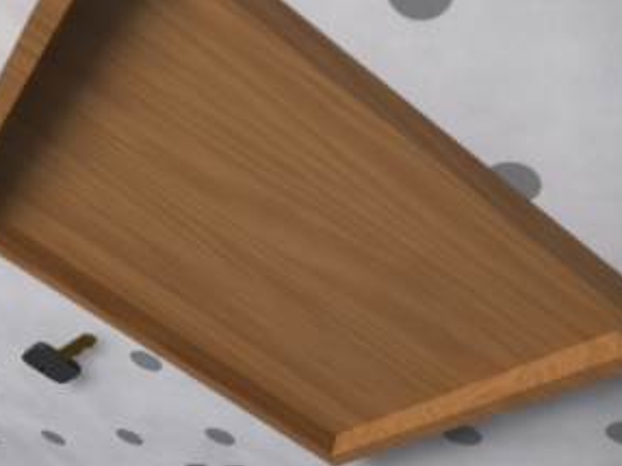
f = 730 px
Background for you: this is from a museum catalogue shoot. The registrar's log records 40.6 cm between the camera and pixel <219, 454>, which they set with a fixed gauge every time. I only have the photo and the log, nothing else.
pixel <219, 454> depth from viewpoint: 40.6 cm
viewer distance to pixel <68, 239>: 28.9 cm
